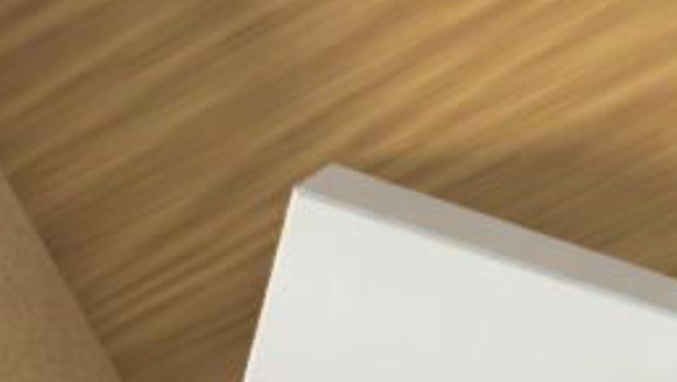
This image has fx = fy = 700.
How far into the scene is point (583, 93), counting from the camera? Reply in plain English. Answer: Roughly 4.3 inches from the viewpoint.
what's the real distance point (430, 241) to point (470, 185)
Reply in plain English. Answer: Roughly 1 inch in a straight line.
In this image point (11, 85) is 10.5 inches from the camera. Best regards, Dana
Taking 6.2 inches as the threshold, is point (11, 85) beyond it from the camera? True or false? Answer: true
